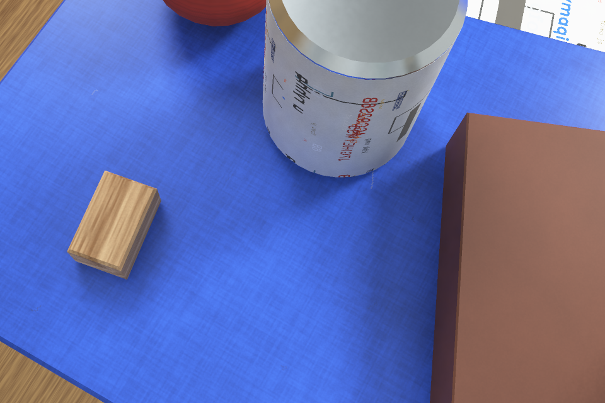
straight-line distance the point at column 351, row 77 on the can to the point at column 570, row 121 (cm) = 17
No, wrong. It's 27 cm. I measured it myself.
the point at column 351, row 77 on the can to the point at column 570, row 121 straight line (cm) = 27
